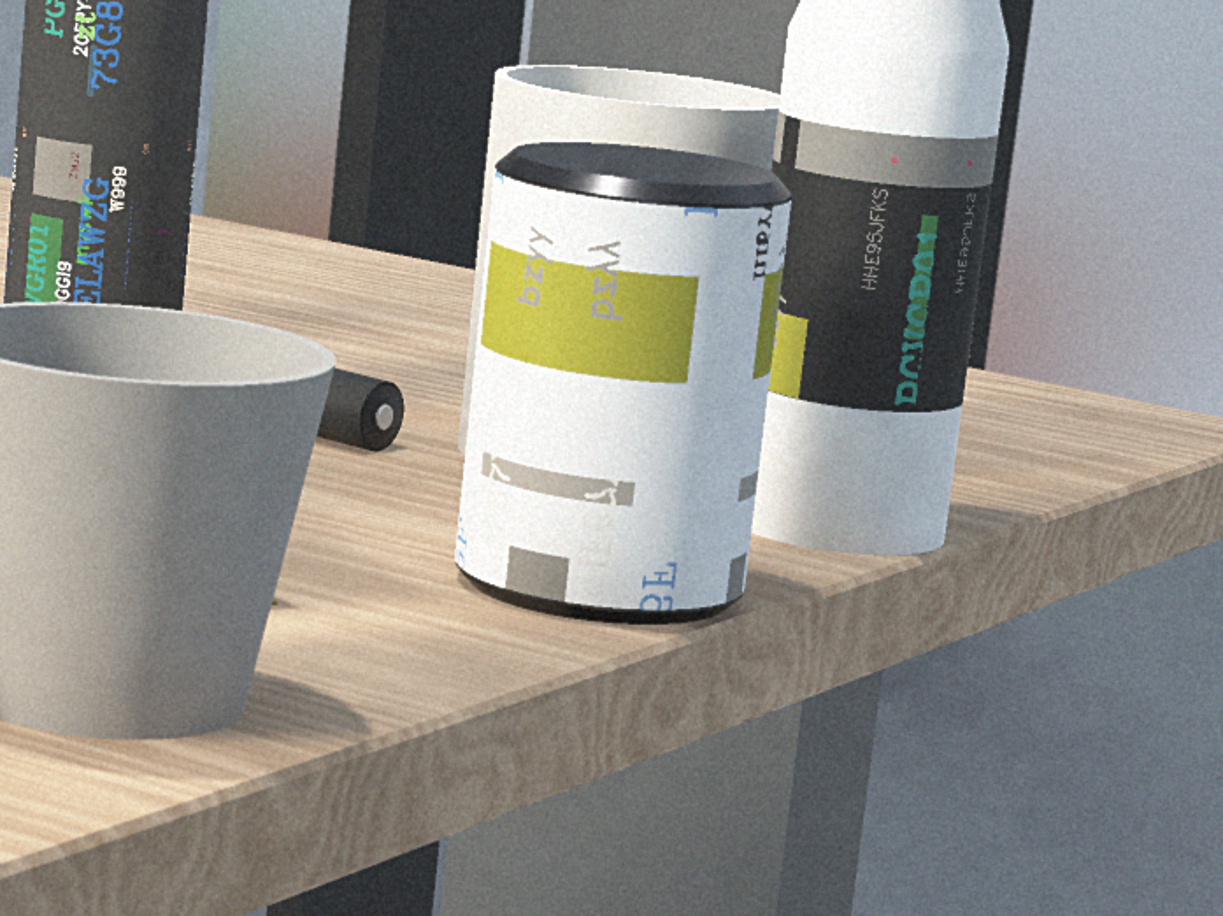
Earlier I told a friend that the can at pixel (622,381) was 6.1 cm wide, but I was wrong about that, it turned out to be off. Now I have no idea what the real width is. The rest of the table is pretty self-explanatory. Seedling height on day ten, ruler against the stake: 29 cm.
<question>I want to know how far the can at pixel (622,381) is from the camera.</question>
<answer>I'd estimate 93.7 cm.</answer>
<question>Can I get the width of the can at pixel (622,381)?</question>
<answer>About 7.3 cm.</answer>
